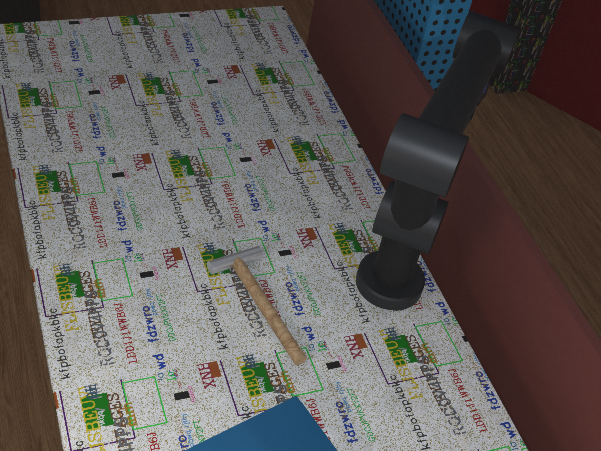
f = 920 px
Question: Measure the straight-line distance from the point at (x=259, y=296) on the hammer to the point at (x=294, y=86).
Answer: 0.7 metres

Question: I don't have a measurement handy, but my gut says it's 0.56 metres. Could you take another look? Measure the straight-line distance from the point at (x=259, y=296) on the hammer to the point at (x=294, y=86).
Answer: 0.7 metres

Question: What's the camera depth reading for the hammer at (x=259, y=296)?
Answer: 1.74 metres

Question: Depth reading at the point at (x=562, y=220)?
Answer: 3.23 metres

